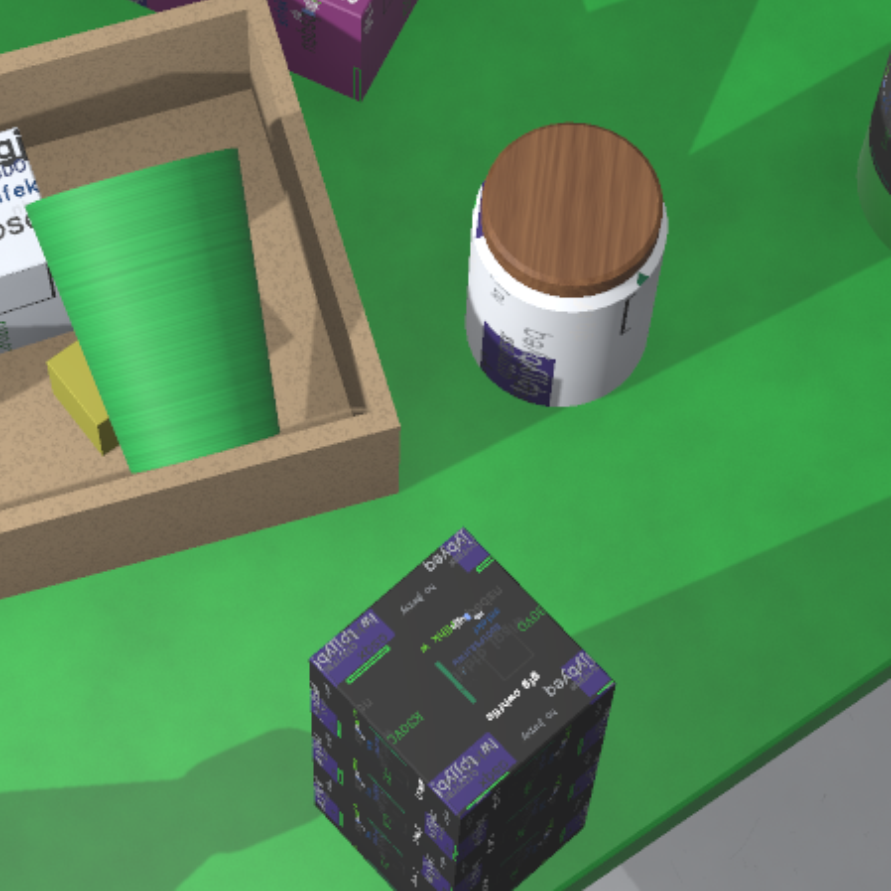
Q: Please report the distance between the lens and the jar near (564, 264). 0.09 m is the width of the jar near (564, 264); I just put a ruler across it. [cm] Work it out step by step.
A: Real size = 9.0 cm (given)
Opposite edges: (471, 258), (659, 271)
Apparent size = √((659 - 471)² + (271 - 258)²) = 188 px
Focal length ≈ 3670 px
Depth = focal length × real size / apparent size = 3670 × 9.0 / 188 = 175.7 cm
